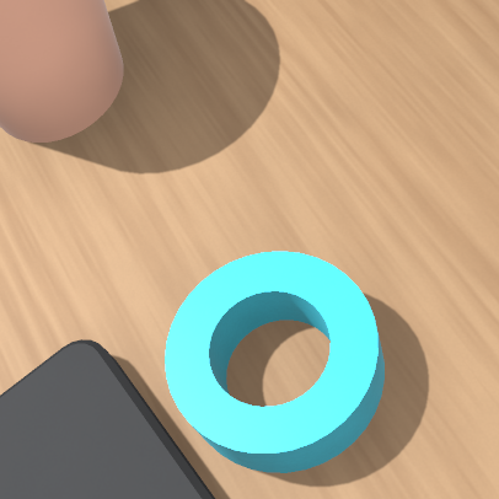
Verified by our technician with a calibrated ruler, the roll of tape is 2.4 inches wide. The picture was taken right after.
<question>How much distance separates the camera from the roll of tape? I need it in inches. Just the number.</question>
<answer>9.7</answer>
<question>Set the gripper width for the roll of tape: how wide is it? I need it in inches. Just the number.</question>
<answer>2.4</answer>
